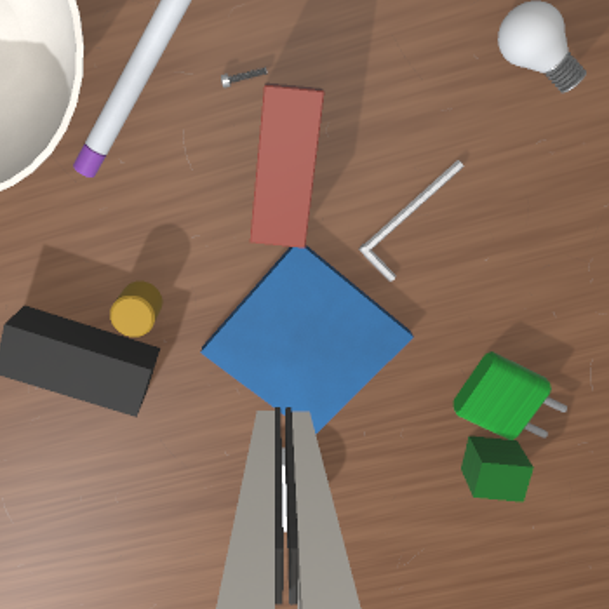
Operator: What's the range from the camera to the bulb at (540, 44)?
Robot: 28.7 cm
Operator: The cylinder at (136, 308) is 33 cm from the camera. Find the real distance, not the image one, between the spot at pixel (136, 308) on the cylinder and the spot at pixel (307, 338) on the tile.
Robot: 9.5 cm
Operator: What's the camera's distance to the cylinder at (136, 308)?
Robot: 33 cm
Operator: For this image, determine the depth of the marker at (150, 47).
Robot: 29.8 cm
